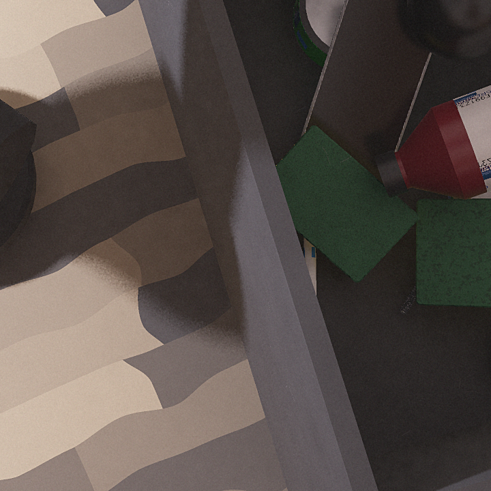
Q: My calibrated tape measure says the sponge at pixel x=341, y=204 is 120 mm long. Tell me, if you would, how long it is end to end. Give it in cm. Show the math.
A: Physical span ≈ 12.0 cm (given)
So the length is 12.0 cm.
